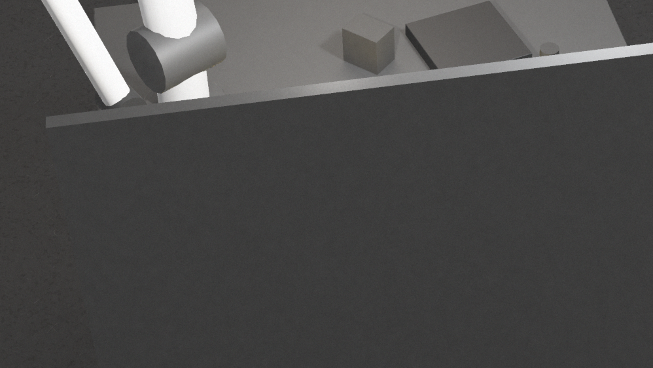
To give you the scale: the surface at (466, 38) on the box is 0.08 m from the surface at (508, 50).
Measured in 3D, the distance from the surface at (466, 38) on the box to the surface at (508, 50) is 0.08 m.
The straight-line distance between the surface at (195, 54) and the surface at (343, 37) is 0.31 m.
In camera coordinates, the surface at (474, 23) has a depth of 2.73 m.
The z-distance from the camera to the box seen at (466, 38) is 2.7 m.
